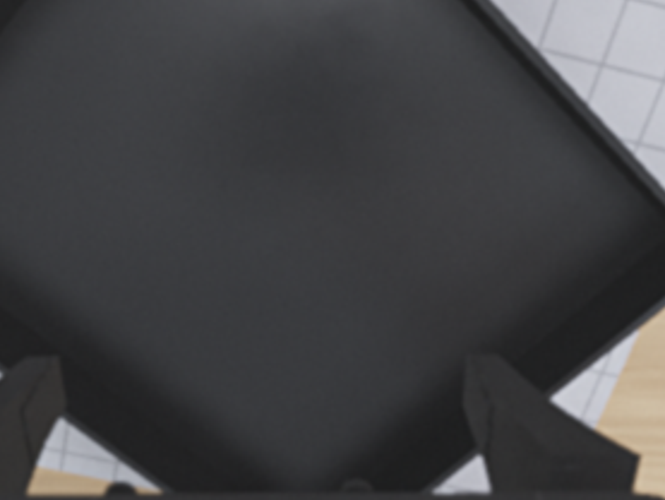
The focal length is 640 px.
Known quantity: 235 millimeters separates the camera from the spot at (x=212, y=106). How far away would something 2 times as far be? 470 millimeters
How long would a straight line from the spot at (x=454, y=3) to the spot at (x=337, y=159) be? 71 millimeters
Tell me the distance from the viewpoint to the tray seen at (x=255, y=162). 244 millimeters
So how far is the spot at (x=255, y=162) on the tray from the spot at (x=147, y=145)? 42 millimeters
